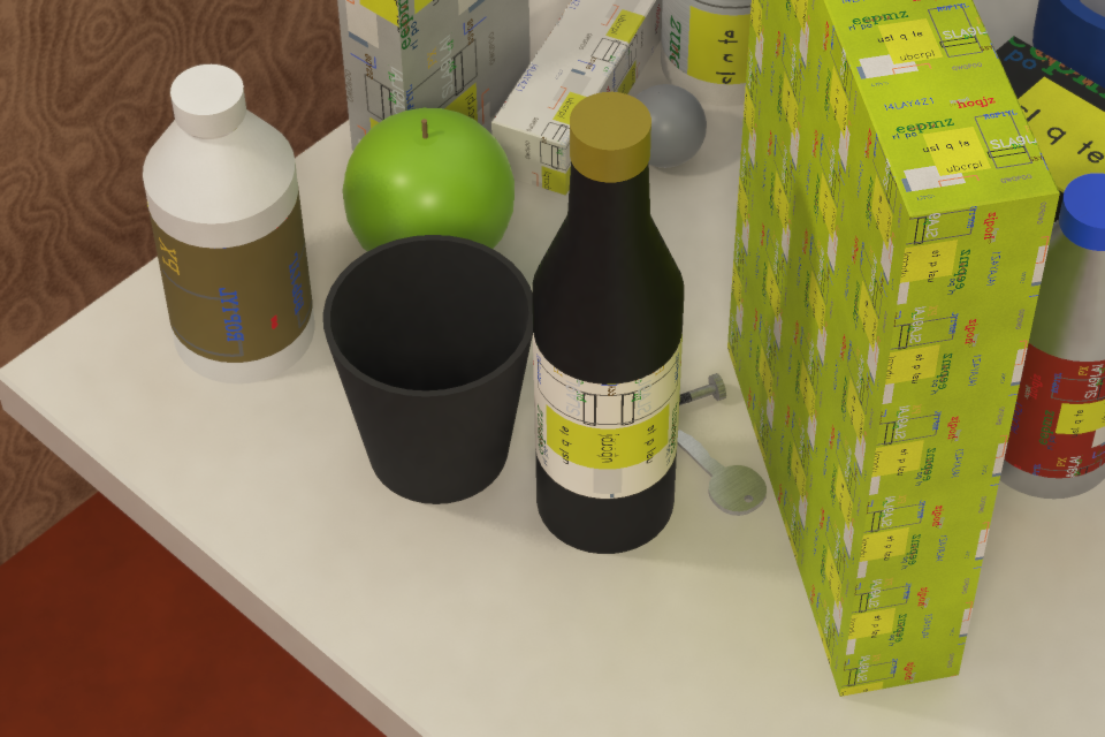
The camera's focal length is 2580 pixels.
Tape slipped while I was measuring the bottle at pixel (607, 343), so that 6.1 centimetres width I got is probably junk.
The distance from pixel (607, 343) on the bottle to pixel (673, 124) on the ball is 24.9 centimetres.
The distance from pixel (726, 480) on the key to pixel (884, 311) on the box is 25.2 centimetres.
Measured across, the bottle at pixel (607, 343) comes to 5.8 centimetres.
